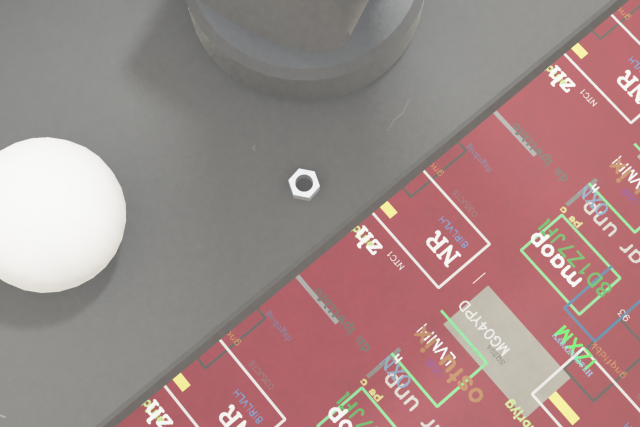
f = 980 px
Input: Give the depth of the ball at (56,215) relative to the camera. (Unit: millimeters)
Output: 391 millimeters
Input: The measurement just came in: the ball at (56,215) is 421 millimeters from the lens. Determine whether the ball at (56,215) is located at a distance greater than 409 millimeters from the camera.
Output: yes
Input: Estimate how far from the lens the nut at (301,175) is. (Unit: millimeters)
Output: 491 millimeters
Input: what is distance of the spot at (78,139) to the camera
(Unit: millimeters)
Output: 500 millimeters
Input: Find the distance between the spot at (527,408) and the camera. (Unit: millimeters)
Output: 1434 millimeters
